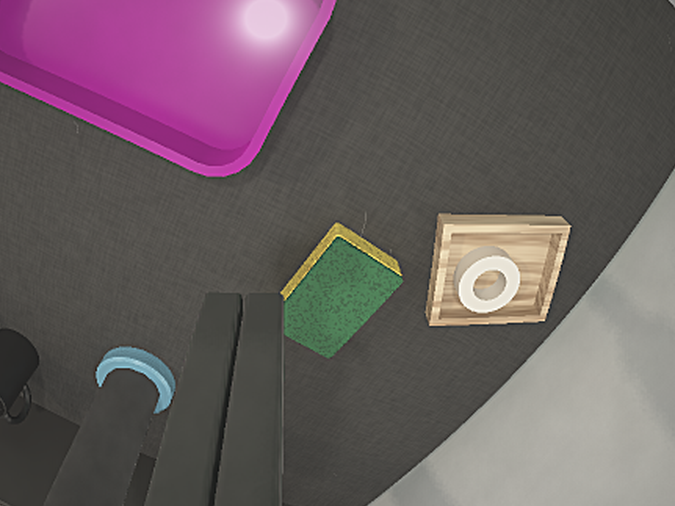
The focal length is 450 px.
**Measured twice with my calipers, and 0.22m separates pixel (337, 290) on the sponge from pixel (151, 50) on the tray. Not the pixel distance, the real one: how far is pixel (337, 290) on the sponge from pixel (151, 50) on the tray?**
0.22m

